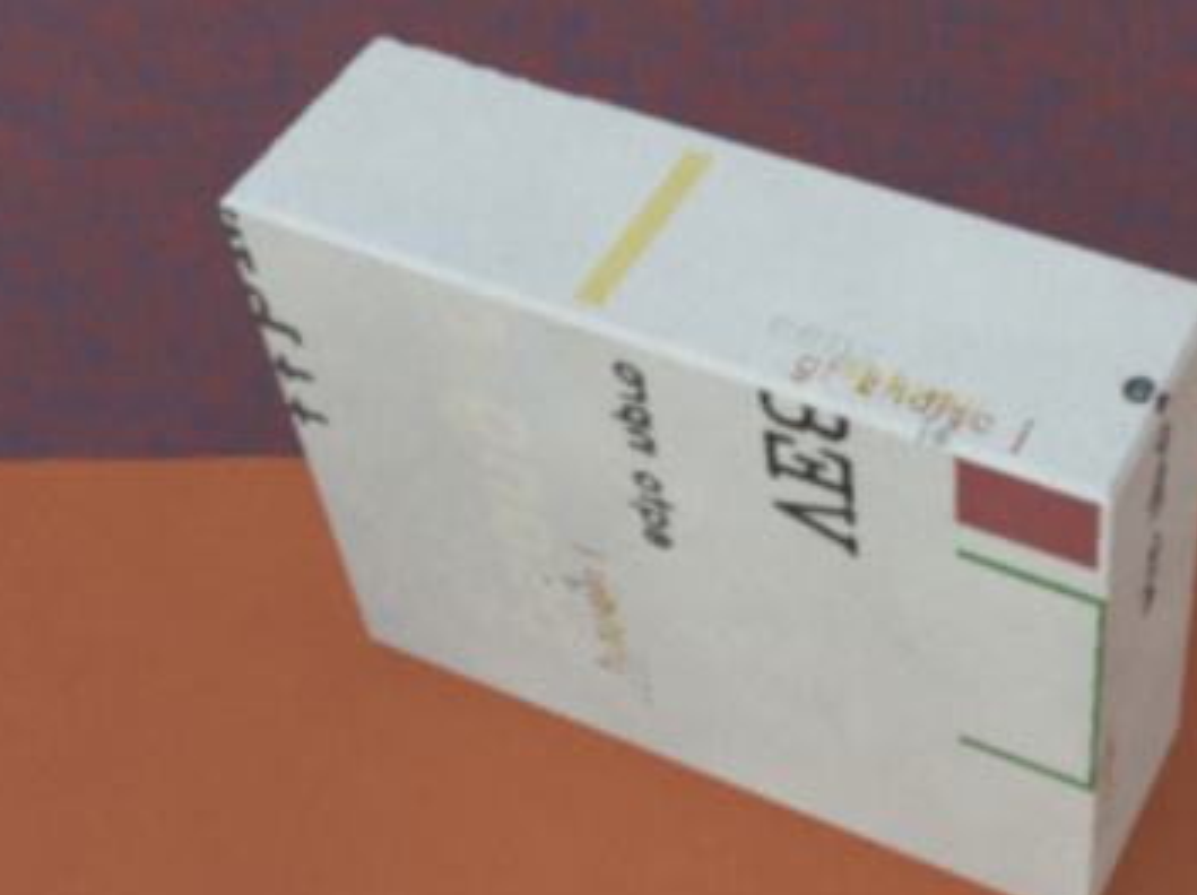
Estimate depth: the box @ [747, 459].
Looks like 194 mm.
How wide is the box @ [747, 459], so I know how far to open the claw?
Around 92 mm across.
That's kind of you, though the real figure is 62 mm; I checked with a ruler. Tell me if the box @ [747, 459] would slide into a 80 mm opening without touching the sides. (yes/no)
Yes.
